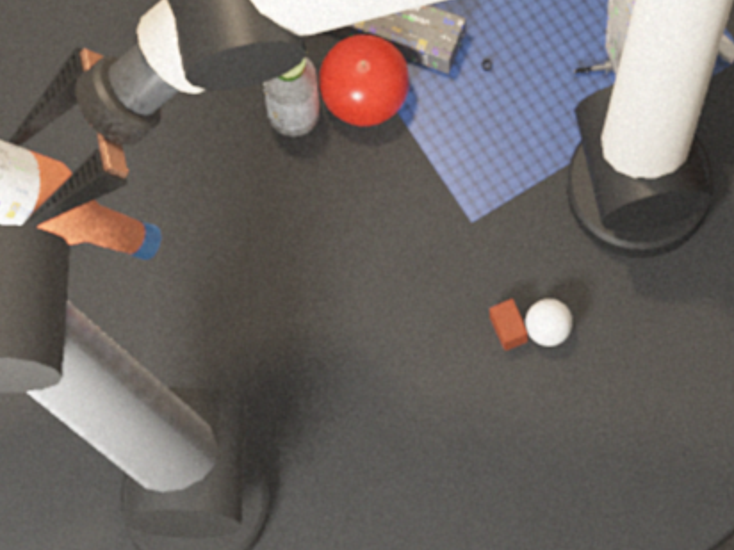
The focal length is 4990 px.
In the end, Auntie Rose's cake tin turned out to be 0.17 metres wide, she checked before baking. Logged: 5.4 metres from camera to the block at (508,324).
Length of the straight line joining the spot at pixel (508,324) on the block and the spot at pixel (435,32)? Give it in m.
Approx. 0.34 metres.
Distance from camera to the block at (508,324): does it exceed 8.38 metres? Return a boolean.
False
